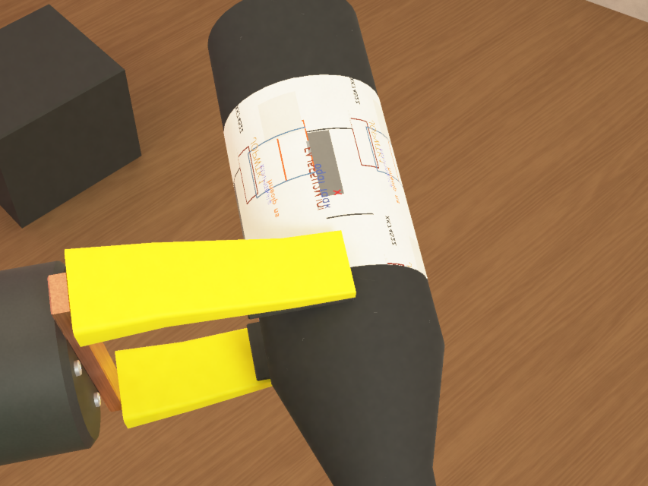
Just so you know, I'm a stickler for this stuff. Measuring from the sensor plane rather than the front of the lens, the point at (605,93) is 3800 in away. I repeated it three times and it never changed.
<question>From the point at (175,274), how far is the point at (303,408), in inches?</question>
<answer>2.4 in</answer>
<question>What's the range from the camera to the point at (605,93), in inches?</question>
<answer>About 82.7 in, going by the photo. Is 3800 in a typo?</answer>
